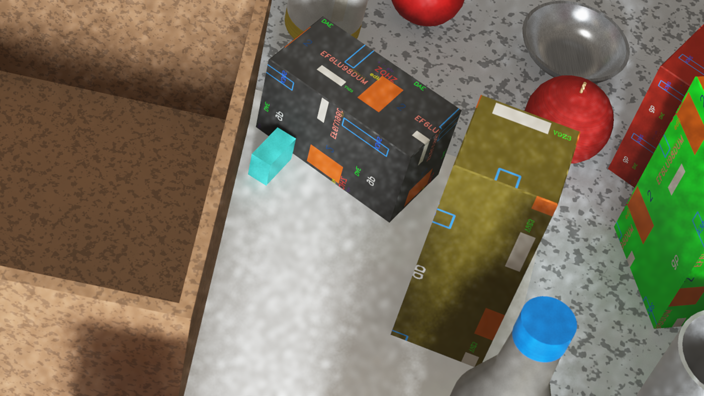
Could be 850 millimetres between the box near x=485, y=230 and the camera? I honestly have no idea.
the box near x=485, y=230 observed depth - 864 millimetres
